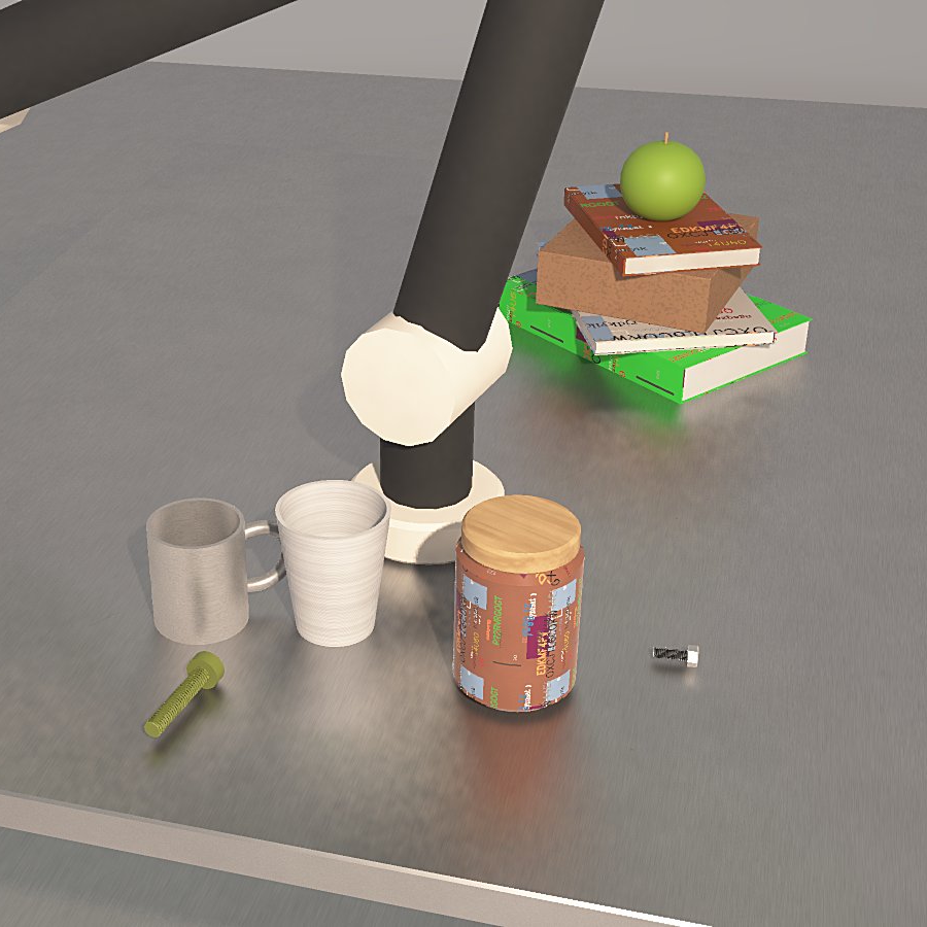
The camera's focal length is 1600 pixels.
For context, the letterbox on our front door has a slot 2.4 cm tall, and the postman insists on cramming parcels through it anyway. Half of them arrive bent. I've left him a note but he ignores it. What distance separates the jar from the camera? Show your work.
Physical size ≈ 13.5 cm
Edges: (515, 711), (521, 496)
Size in the image = √((521 - 515)² + (711 - 496)²) = 215 px
Depth = focal length · physical size / size in the image = 1600 · 13.5 / 215 = 100.5 cm
